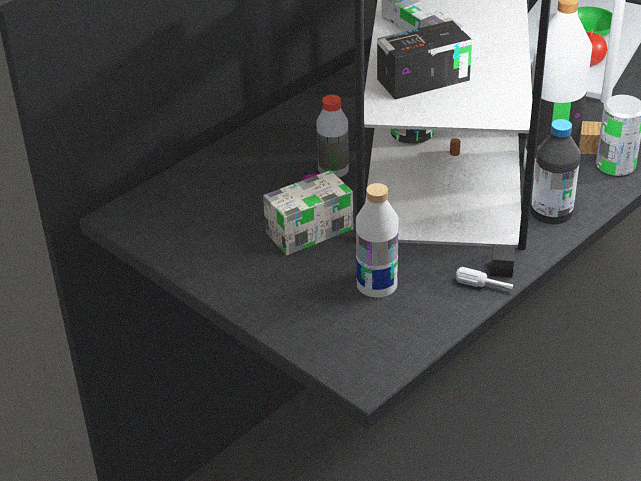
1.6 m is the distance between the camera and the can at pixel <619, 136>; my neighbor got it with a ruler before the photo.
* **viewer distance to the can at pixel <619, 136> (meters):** 1.6
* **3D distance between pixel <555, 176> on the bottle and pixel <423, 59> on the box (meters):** 0.22
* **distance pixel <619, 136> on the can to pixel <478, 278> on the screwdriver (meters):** 0.3
